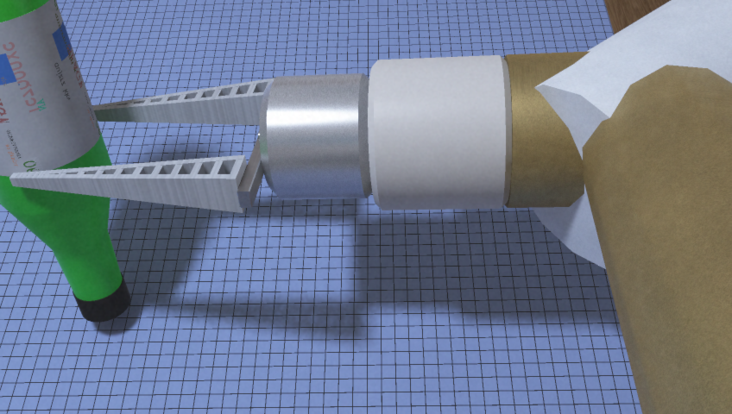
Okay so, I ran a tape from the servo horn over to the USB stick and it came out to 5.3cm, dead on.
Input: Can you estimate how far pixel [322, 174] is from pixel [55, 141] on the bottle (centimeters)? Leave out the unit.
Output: 13.2
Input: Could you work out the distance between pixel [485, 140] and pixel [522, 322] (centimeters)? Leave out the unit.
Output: 16.7
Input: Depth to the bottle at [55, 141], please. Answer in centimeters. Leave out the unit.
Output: 34.8
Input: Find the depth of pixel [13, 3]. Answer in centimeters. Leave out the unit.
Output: 31.1
